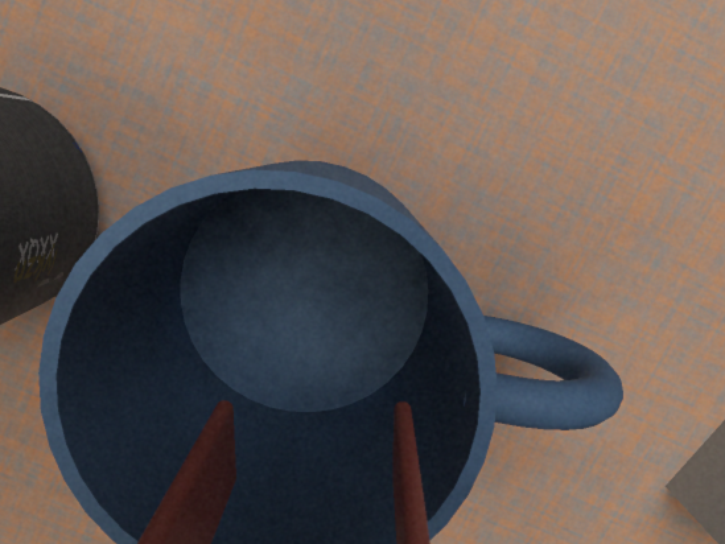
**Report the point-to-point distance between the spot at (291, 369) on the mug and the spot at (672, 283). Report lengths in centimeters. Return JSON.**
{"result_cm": 12}

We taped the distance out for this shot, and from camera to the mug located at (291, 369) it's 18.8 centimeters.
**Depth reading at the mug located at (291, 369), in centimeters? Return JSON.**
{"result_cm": 18.8}

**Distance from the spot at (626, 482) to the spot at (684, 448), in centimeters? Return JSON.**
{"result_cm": 2.2}

